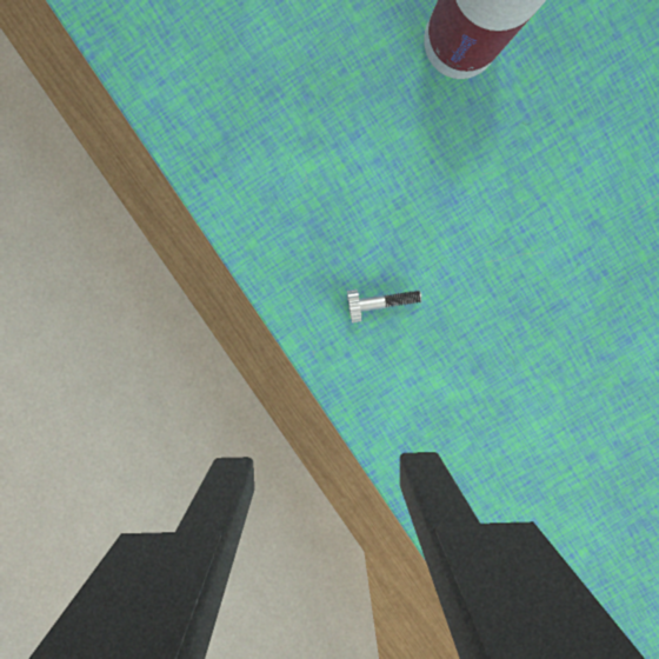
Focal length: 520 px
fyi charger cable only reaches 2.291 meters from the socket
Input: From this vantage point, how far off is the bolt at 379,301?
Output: 0.37 meters
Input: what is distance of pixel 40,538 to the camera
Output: 0.462 meters
